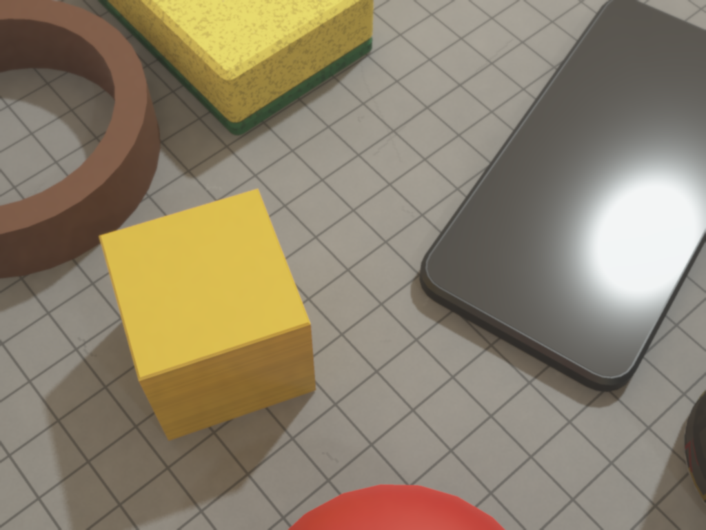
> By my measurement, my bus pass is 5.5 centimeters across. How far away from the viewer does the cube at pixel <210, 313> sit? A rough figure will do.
23 centimeters.
